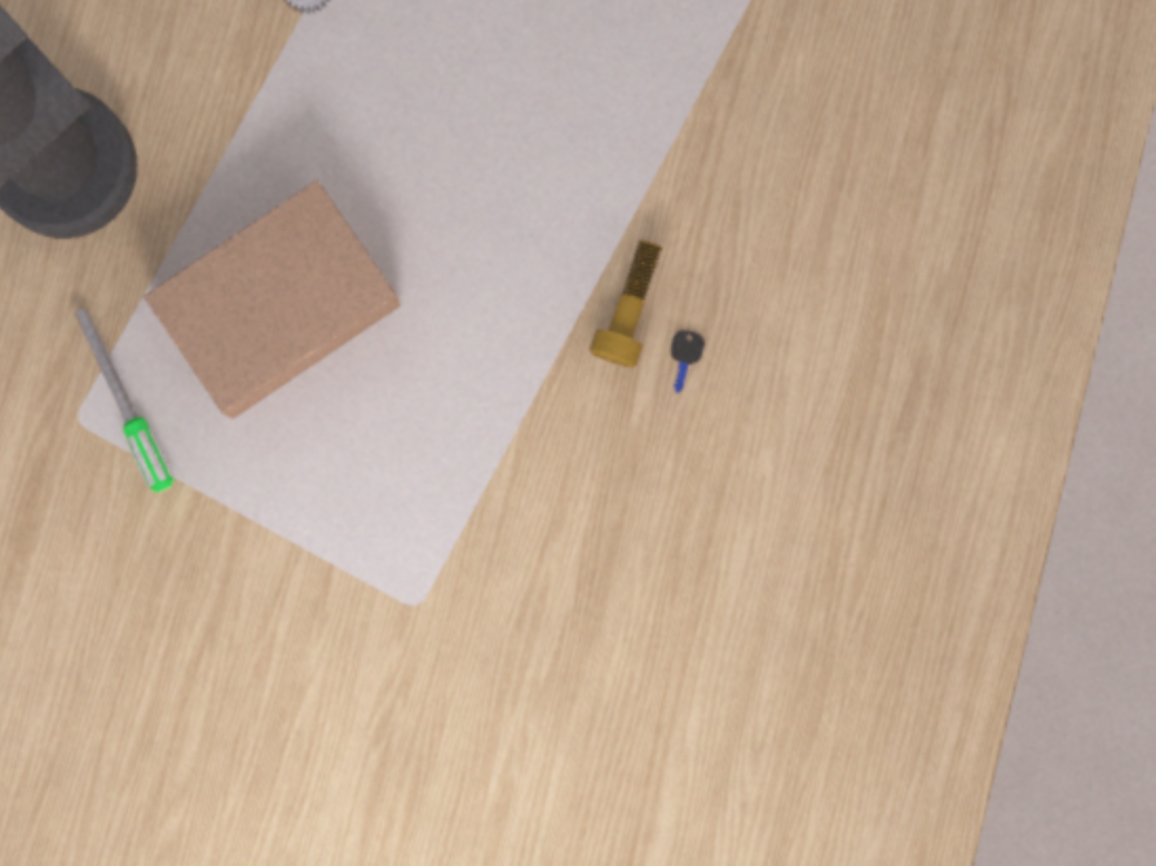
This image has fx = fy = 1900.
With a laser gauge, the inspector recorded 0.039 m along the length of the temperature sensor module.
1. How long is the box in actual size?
About 0.123 m.
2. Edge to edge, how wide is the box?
About 0.087 m.
